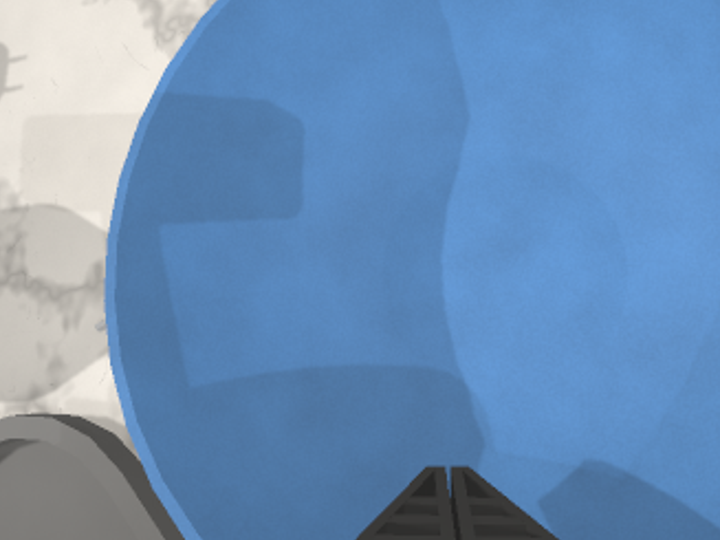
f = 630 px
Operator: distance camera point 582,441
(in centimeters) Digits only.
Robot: 15.8
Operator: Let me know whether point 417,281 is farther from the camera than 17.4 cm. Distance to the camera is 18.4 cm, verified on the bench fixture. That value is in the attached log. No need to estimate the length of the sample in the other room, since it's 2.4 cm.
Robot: Yes.
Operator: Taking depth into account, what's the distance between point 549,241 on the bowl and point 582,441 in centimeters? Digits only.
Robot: 5.3
